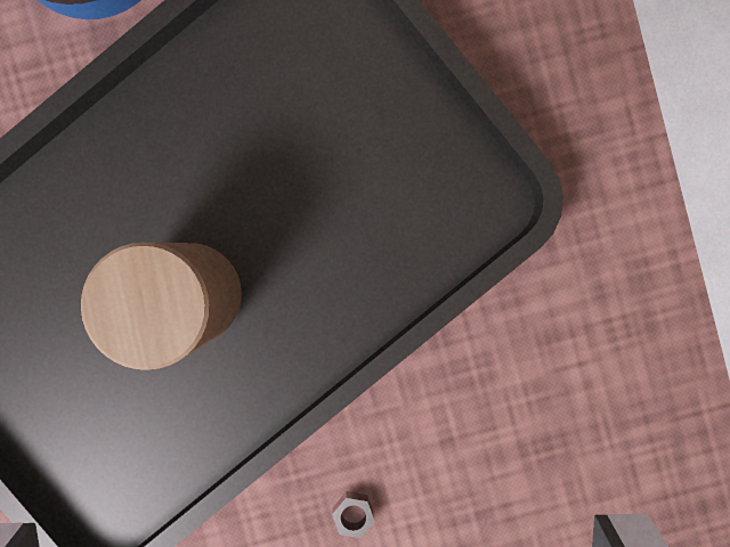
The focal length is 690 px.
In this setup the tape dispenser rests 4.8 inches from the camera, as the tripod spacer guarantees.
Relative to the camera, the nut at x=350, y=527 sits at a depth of 9.3 inches.
